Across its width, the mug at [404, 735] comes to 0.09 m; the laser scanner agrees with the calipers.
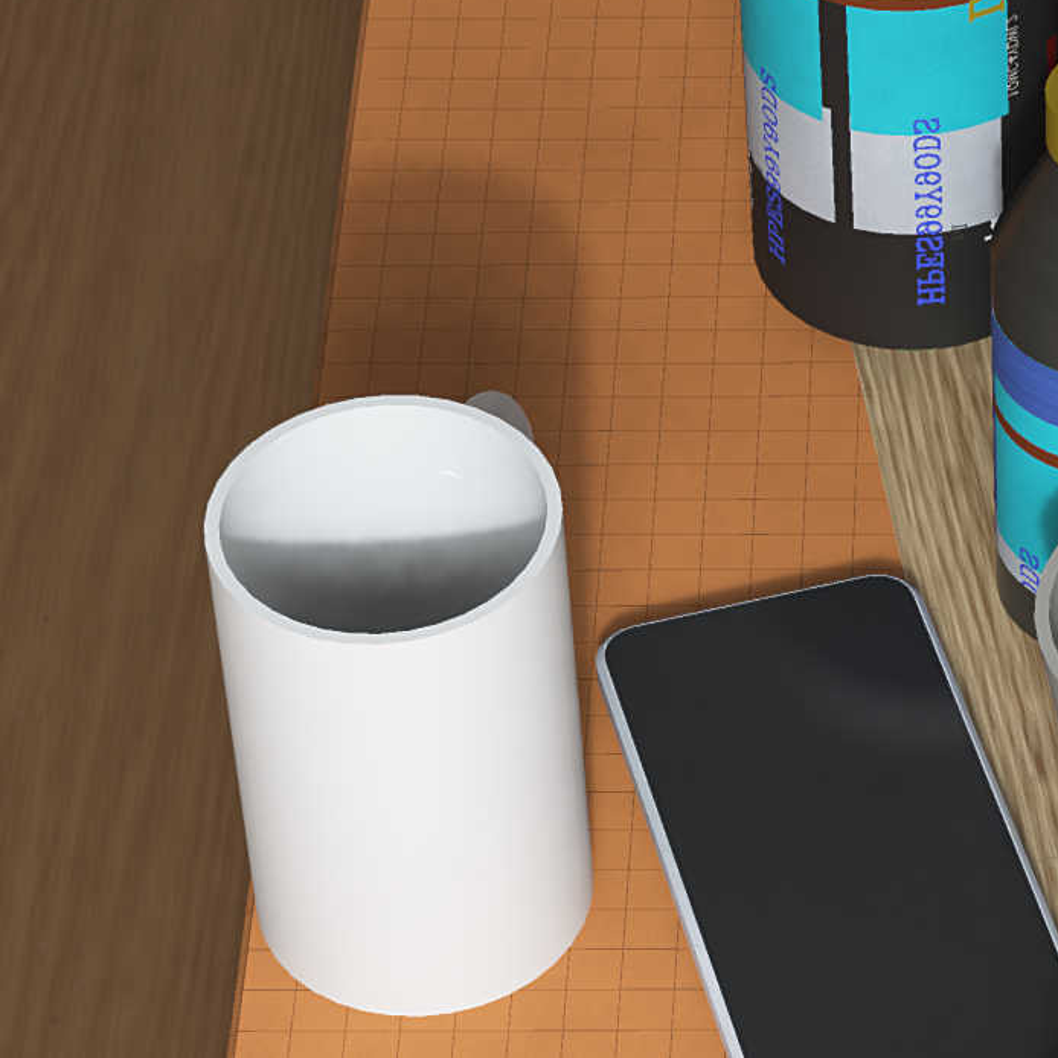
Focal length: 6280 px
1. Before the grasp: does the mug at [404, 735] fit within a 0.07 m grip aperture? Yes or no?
No
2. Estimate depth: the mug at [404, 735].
1.61 m
